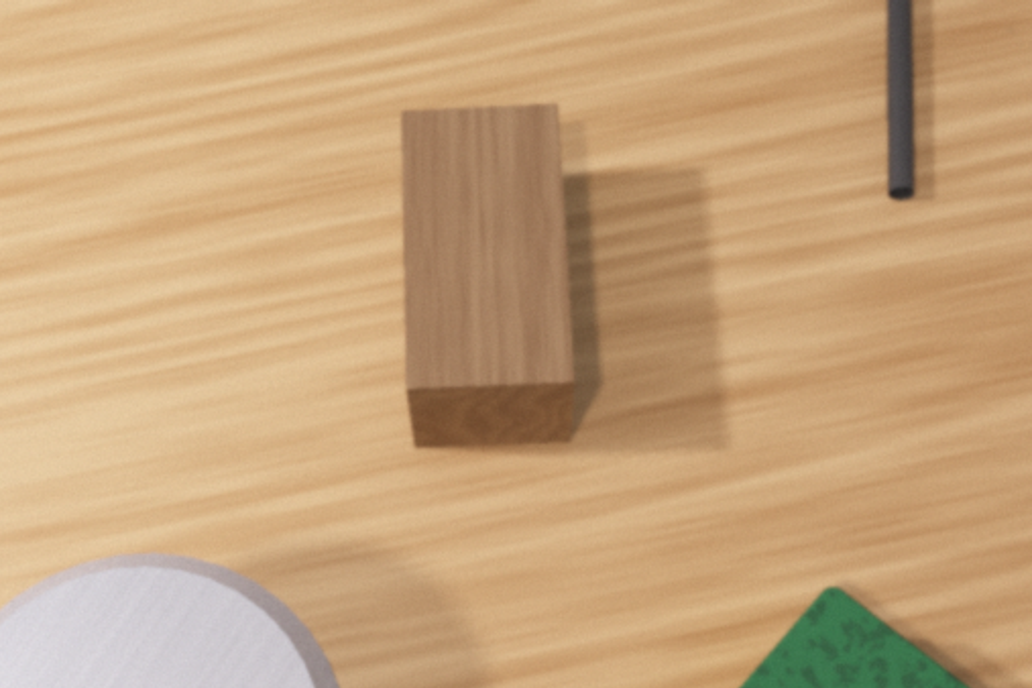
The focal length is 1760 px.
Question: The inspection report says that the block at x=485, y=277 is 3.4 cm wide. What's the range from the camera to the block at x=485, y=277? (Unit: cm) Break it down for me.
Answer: Actual size = 3.4 cm (as stated)
Edge pixels: (403, 279), (566, 272)
Size in the image = √((566 - 403)² + (279 - 272)²) = 163 px
Distance from the camera = focal length × actual size / size in the image = 1760 × 3.4 / 163 = 36.7 cm
